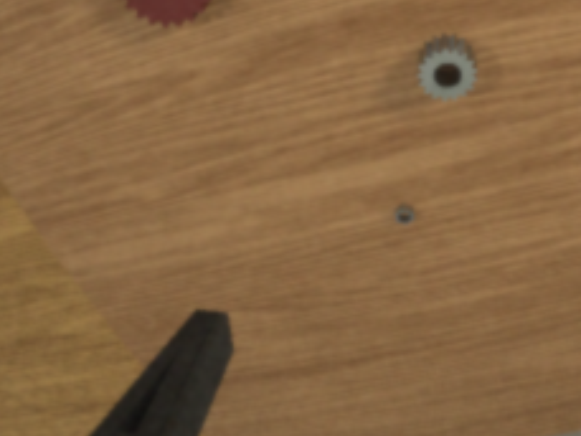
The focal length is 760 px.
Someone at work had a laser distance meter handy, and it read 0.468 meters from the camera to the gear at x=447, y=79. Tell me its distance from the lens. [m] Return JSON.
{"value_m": 0.468}

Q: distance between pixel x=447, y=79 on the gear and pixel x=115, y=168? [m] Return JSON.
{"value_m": 0.261}

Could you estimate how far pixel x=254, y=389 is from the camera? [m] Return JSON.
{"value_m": 0.735}

